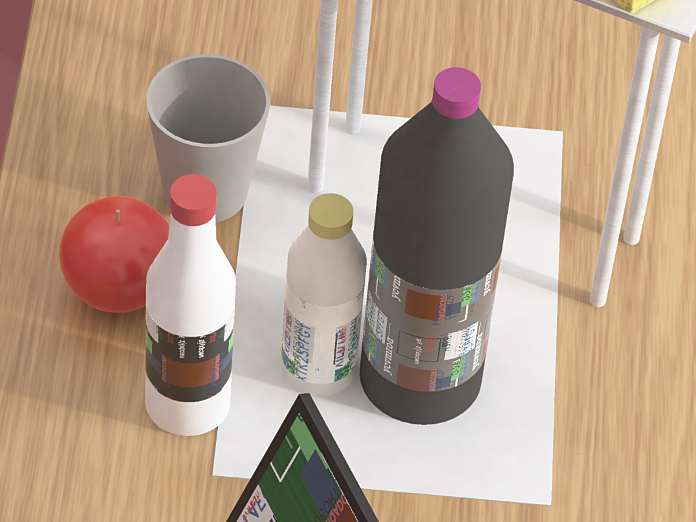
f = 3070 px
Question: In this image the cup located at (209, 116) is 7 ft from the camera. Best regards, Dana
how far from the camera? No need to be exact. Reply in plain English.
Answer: The depth is 7 ft.

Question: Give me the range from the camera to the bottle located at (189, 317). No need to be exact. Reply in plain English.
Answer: 6 ft.

